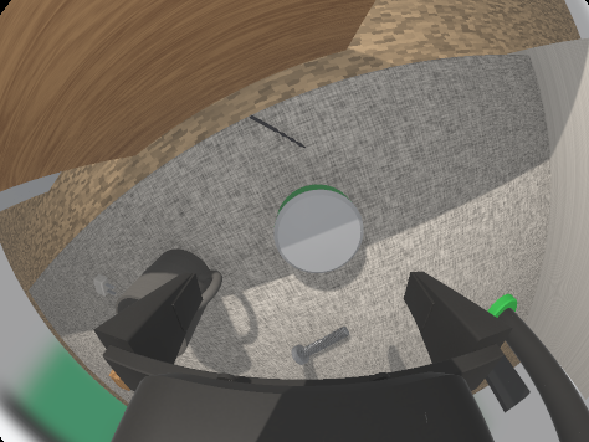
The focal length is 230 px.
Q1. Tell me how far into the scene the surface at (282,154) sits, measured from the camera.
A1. 21.6 cm

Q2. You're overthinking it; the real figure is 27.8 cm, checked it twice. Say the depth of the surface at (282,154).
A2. 27.8 cm

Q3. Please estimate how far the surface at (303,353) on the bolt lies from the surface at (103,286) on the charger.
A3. 42.1 cm

